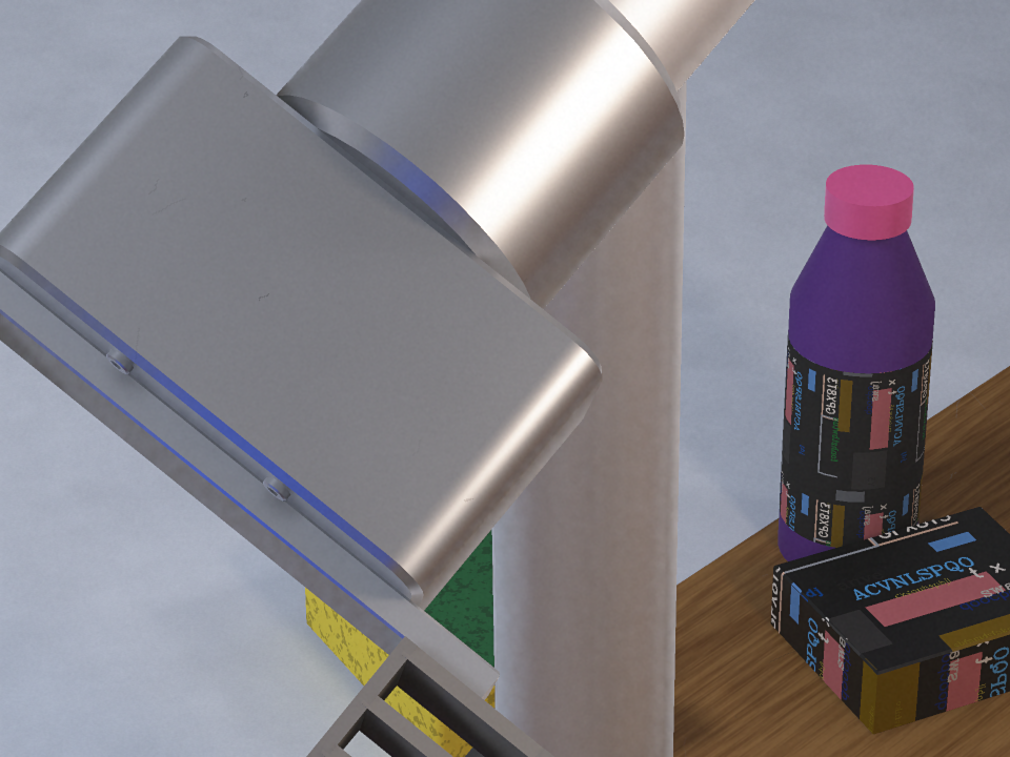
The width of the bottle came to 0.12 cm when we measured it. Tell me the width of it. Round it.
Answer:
I think there's been a mix-up: it looks like 5 cm, not 0.12 cm.
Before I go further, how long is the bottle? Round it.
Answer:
Maybe 14 cm.
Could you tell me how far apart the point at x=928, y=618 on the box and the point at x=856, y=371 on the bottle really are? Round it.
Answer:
That's roughly 9 cm.
